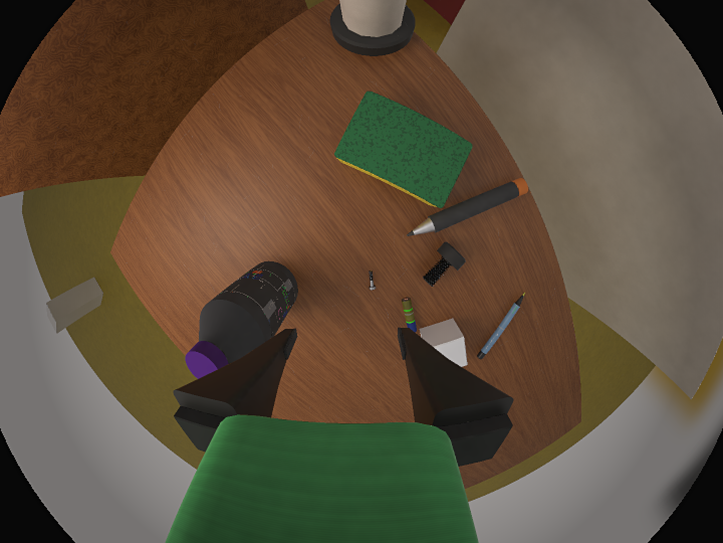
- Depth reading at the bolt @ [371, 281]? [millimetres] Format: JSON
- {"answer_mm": 263}
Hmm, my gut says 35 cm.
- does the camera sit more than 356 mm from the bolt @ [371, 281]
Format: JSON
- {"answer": false}
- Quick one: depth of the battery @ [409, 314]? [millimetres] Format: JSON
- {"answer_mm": 269}
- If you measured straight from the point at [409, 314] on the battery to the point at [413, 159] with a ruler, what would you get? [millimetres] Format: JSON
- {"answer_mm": 164}
